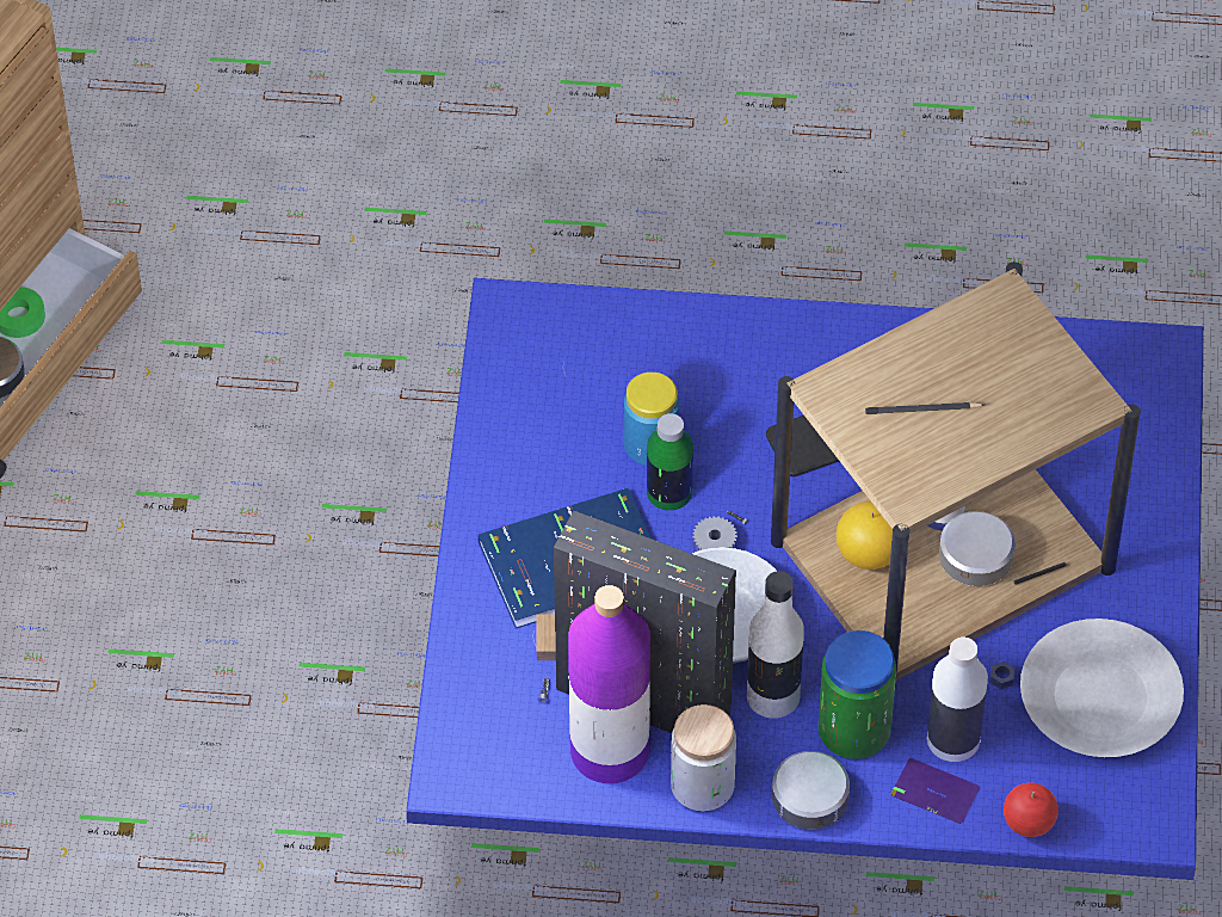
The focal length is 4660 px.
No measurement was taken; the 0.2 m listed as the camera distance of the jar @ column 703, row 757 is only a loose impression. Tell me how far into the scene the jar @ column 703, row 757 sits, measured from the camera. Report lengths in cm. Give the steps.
Actual size ≈ 6.9 cm
Endpoints: (671, 757), (734, 757)
Apparent size = 734 - 671 = 63 px
Depth = focal length * actual size / apparent size = 4660 * 6.9 / 63 = 510.4 cm
